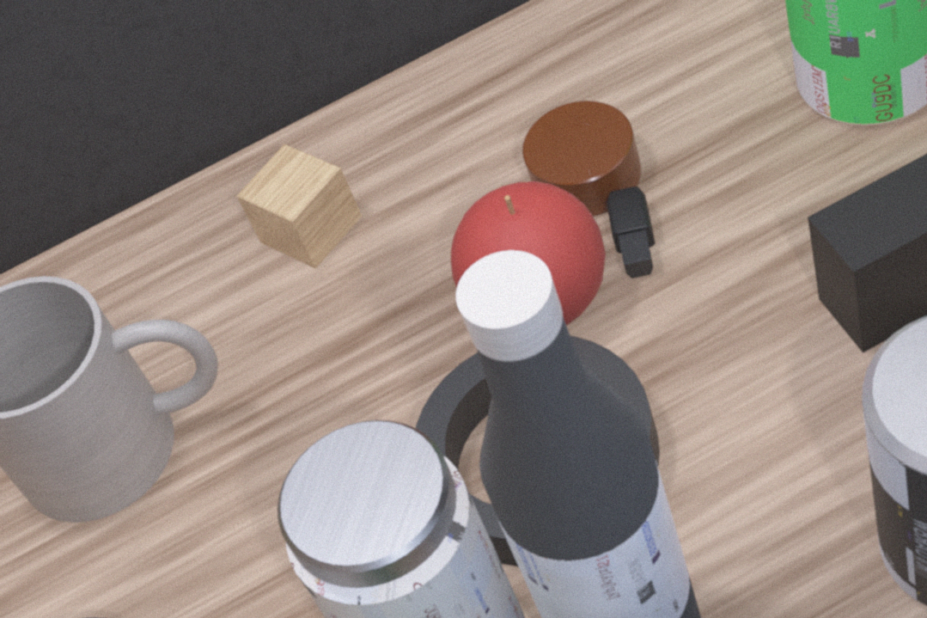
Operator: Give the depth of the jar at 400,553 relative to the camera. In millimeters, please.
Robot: Looks like 623mm.
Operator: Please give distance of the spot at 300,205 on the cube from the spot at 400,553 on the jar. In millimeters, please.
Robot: It's about 282mm.
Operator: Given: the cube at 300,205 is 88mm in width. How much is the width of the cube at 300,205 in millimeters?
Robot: 88mm
